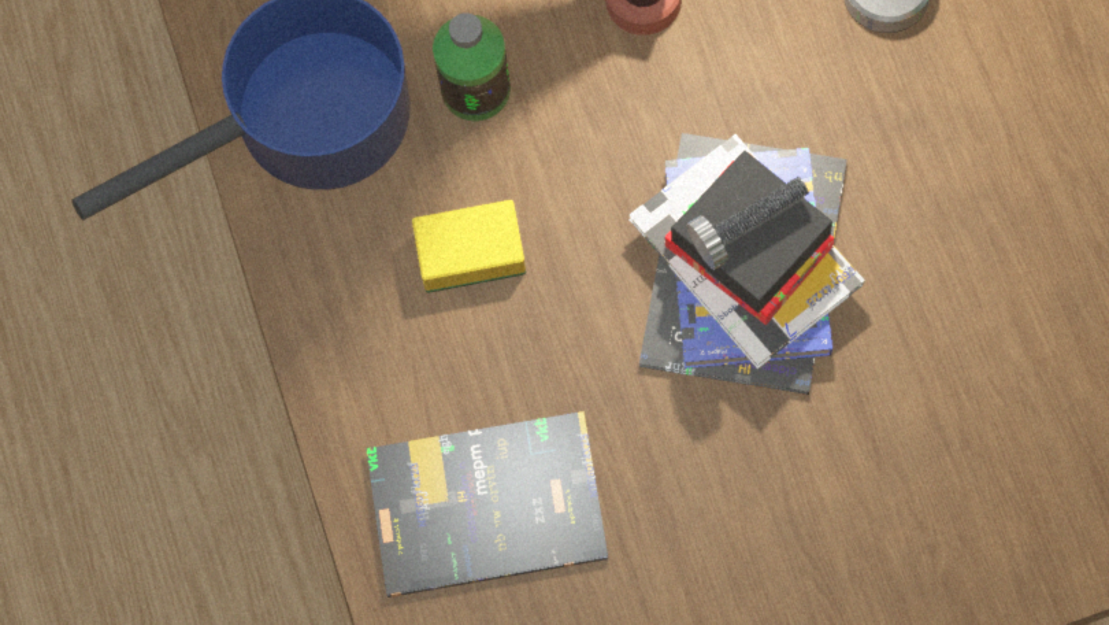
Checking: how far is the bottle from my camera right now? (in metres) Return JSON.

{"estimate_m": 2.72}

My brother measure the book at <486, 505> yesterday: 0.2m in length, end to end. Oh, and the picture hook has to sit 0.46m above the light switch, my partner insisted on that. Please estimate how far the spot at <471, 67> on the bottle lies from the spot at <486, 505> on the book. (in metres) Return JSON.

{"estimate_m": 0.4}

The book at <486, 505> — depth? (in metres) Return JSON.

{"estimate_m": 2.66}

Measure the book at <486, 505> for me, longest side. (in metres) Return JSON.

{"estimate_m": 0.2}

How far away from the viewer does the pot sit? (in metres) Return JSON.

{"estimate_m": 2.82}

